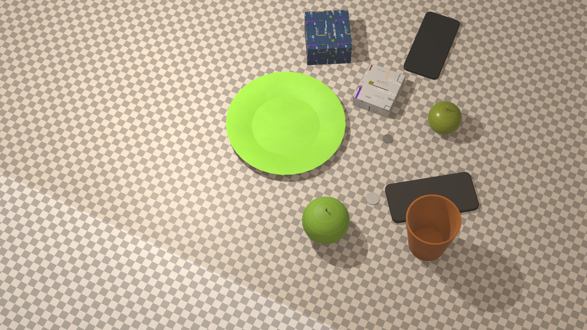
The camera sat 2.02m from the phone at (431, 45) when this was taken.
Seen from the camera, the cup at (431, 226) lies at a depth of 1.84m.
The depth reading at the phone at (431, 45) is 2.02m.
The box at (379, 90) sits 1.95m from the camera.
